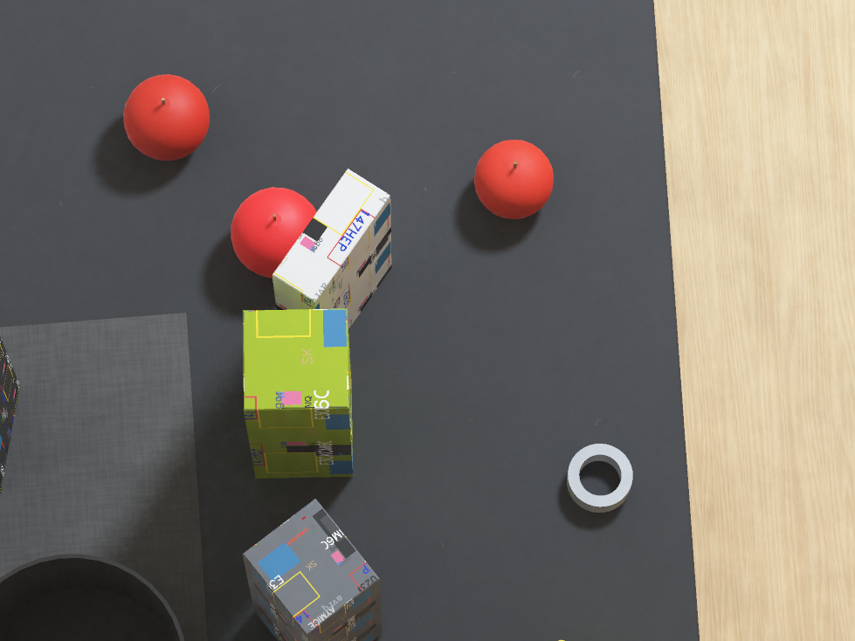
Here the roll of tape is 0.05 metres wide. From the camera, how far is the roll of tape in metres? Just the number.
2.62
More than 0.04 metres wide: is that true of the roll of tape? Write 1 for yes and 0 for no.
1
